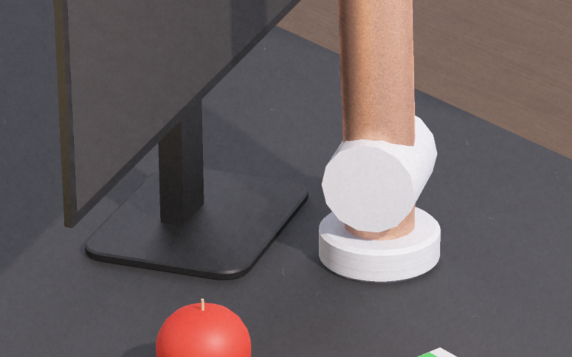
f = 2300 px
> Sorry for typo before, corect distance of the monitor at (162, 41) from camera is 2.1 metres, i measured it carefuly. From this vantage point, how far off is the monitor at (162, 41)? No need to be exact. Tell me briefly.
Based on your figure, 2.1 metres.
